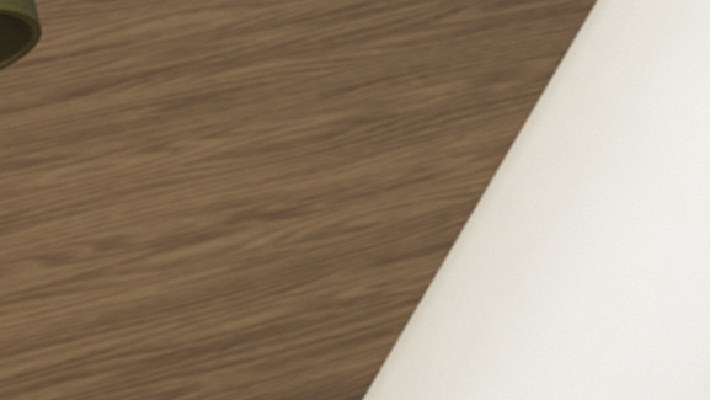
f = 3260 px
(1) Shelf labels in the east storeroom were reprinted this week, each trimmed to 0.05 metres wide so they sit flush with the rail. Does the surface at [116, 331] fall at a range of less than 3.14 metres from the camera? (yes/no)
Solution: Yes
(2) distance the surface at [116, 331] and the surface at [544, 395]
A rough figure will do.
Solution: Approx. 1.91 metres
